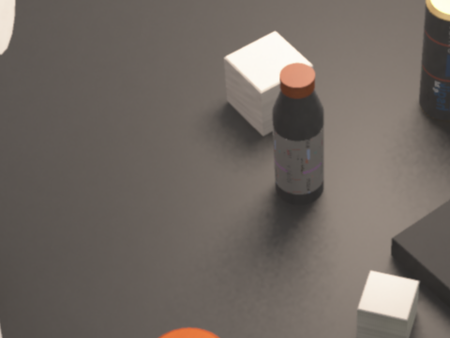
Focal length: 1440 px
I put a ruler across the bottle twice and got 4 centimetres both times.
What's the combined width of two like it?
8 centimetres.
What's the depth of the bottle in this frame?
113 centimetres.
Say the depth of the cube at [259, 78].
121 centimetres.
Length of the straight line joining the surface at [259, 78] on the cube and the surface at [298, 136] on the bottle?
10 centimetres.
